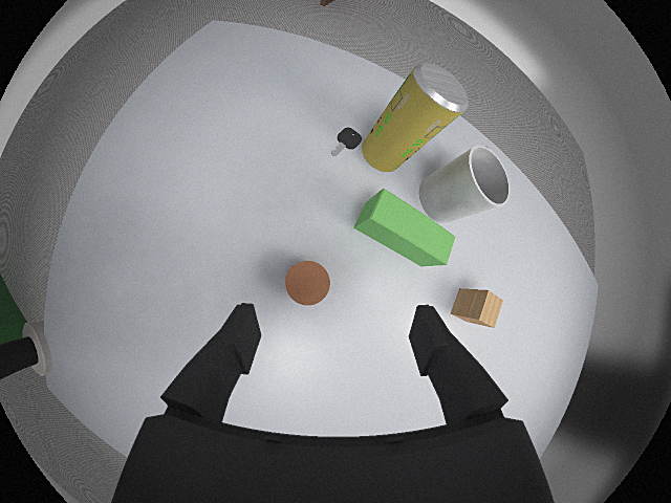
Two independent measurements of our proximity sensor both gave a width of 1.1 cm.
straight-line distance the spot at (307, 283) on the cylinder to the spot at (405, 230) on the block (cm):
10
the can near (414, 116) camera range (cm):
15.3
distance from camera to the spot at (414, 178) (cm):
26.7
